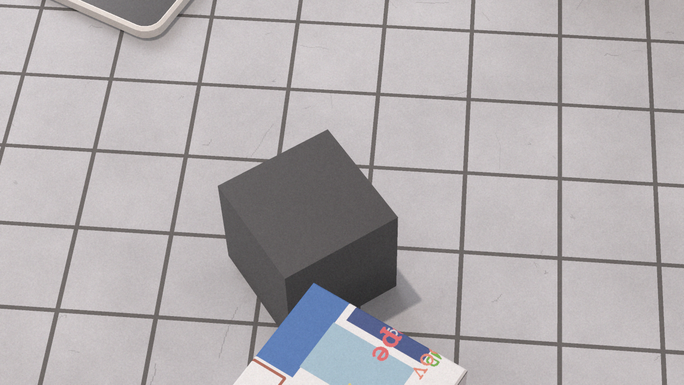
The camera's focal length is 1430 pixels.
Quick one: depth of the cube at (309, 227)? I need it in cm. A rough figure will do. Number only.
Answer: 57
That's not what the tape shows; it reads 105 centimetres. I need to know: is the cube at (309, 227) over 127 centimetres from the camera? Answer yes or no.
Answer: No.
